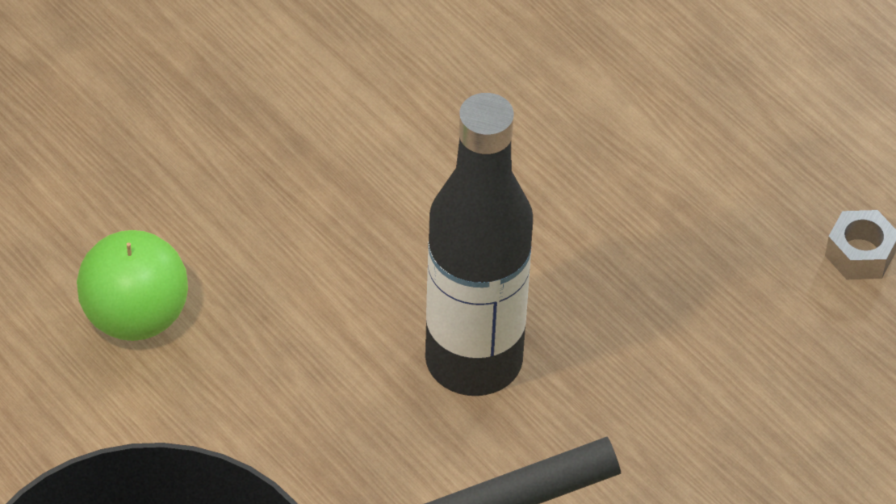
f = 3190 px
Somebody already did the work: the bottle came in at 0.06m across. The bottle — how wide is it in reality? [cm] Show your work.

Actual size = 6.0 cm (from the question)
Answer: 6.0 cm
